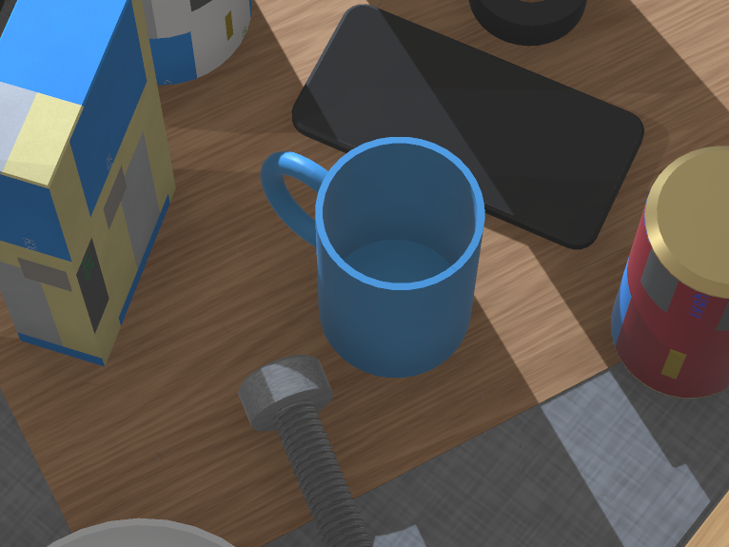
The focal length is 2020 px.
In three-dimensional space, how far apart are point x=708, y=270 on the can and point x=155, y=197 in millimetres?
About 254 millimetres.
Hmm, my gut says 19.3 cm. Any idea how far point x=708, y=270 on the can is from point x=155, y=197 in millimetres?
About 254 millimetres.
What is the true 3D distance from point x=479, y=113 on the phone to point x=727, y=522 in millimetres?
About 906 millimetres.
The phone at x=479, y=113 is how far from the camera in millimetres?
About 938 millimetres.
